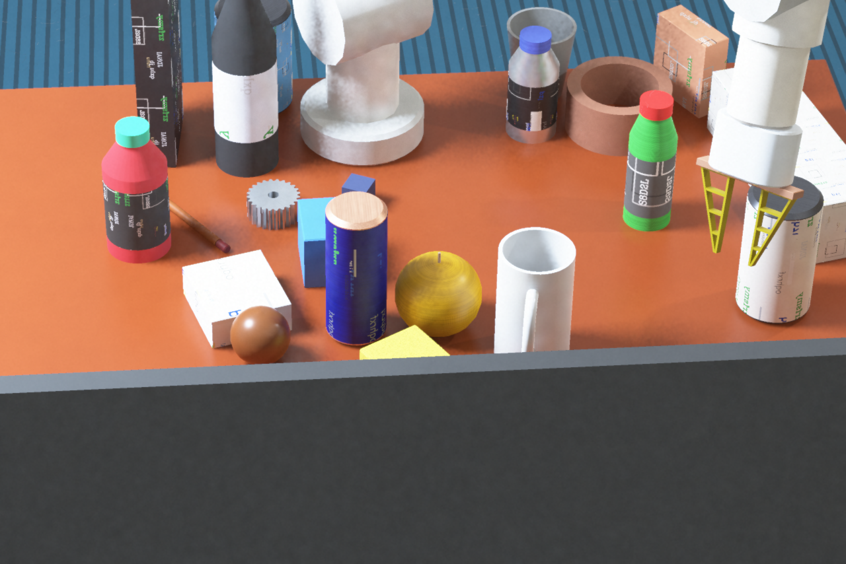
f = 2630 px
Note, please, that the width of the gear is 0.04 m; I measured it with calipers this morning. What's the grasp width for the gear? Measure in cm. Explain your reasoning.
Physical size ~ 4.0 cm, as given
No estimate is needed, so the answer is 4.0 cm.
